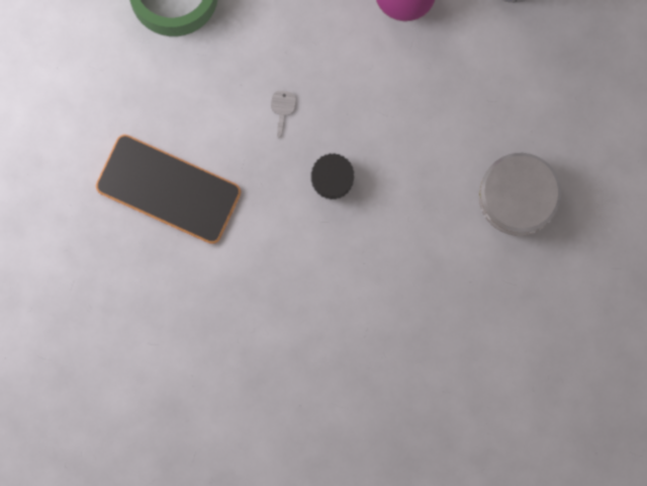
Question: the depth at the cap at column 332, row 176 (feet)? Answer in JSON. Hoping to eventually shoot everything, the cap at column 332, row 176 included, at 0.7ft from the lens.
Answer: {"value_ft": 7.6}

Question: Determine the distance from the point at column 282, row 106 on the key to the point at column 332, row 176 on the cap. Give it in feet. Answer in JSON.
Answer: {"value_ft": 0.3}

